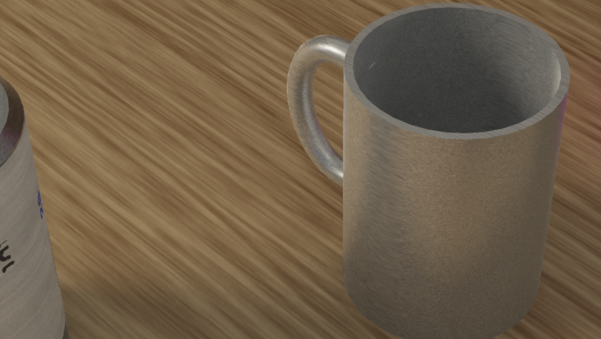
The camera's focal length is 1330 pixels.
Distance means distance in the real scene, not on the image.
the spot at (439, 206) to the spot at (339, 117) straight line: 6 inches
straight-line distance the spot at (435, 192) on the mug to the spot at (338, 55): 3 inches
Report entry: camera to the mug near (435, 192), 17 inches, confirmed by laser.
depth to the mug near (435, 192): 17 inches
